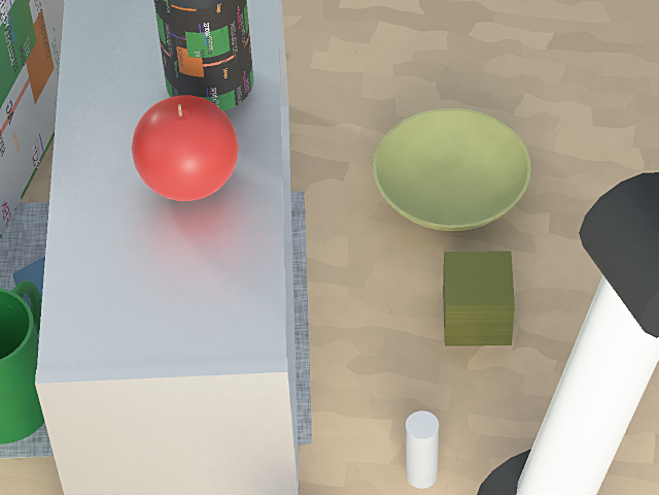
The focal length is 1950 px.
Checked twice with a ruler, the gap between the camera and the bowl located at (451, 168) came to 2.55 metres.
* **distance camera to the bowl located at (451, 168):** 2.55 metres
